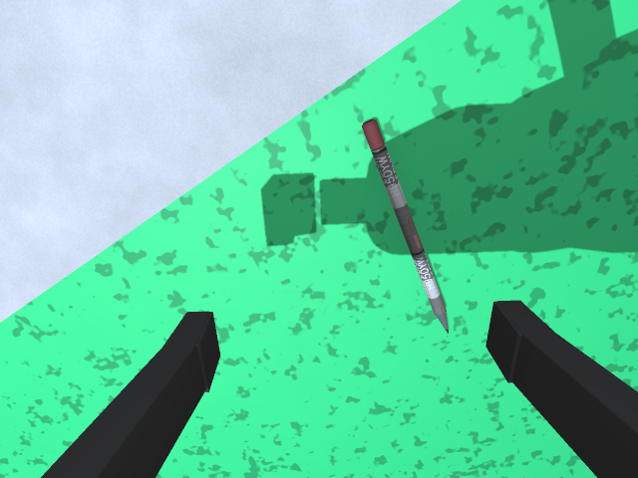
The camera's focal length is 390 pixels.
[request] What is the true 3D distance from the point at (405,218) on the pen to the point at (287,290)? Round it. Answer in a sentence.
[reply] The Euclidean distance from the point at (405,218) on the pen to the point at (287,290) measures 7 cm.
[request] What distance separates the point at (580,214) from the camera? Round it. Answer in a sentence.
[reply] Seen from the camera, the point at (580,214) lies at a depth of 20 cm.
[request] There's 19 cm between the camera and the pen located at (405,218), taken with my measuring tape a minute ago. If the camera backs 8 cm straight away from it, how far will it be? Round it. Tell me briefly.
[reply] It works out to 27 cm.
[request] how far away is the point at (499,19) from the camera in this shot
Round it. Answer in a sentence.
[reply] The camera is separated from the point at (499,19) by 16 cm.
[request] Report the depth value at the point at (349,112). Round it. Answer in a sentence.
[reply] Measured from the camera, the point at (349,112) is 18 cm away.
